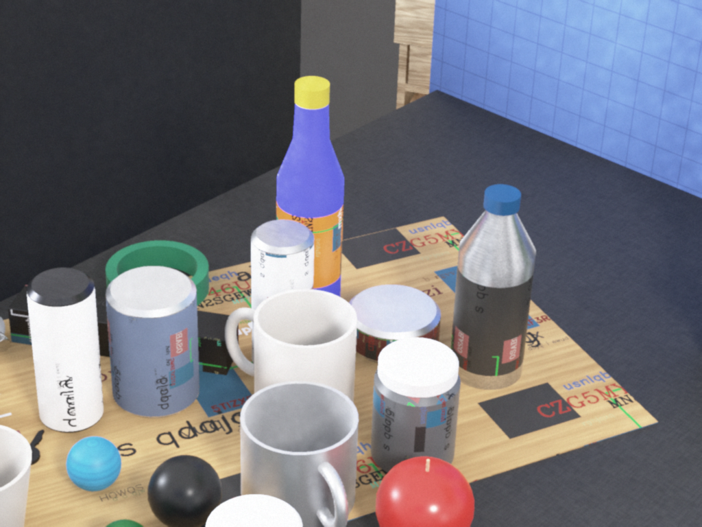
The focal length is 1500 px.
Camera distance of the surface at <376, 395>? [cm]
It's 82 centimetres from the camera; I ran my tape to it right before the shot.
82 centimetres

